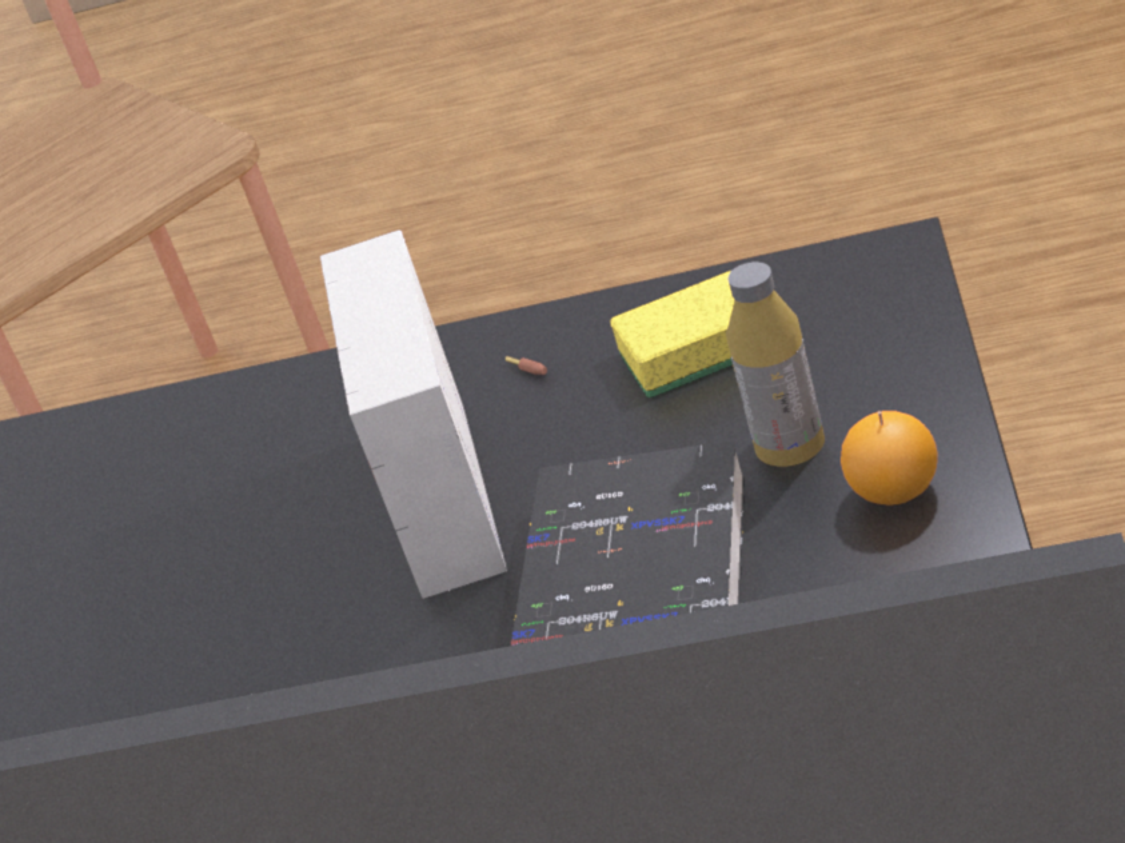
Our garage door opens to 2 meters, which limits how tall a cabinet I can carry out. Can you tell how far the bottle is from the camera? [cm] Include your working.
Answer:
Actual size ≈ 5.0 cm
Opposite edges: (735, 372), (805, 355)
Size in the image = √((805 − 735)² + (372 − 355)²) = 72 px
Focal length ≈ 2070 px
Distance from the camera = focal length × actual size / size in the image = 2070 × 5.0 / 72 = 143.8 cm
